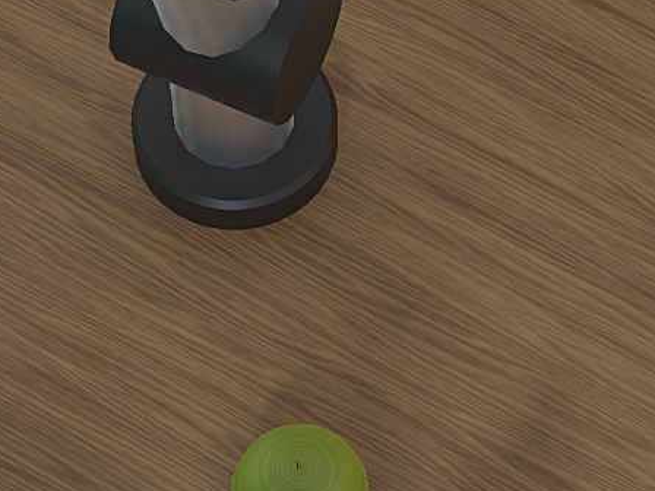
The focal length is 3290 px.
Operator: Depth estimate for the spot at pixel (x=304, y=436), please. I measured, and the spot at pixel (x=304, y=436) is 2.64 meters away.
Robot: 2.64 meters
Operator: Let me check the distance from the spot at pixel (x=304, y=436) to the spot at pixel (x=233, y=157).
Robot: 0.28 meters
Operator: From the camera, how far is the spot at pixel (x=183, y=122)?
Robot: 2.78 meters
